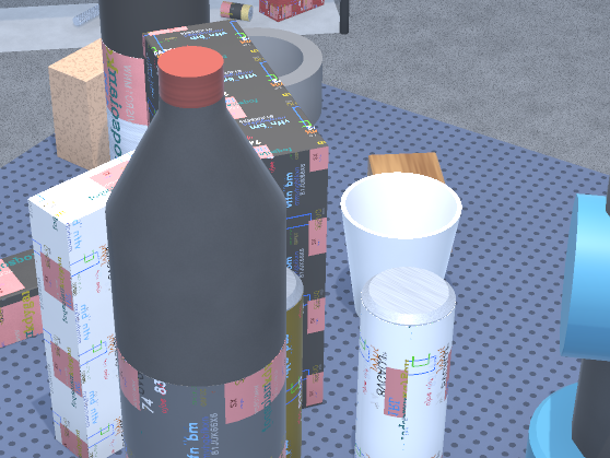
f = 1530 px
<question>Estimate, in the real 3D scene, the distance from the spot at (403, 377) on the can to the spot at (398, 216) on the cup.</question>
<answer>22.4 cm</answer>
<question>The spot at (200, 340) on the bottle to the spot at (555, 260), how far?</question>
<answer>44.4 cm</answer>
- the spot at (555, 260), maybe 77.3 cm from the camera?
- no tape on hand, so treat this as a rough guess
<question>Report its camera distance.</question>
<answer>111.2 cm</answer>
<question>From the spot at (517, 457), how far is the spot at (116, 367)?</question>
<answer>25.2 cm</answer>
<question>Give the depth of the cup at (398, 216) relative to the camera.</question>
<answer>106 cm</answer>
